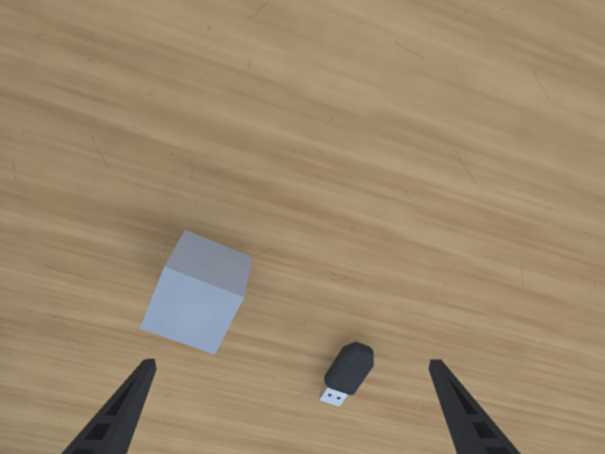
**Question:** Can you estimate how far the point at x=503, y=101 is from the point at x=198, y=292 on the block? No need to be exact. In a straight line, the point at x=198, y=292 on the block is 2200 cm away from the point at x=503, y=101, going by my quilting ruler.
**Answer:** Roughly 14 cm. The 2200 cm figure must have the wrong number or unit.

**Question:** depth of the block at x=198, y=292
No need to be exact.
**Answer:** 16 cm

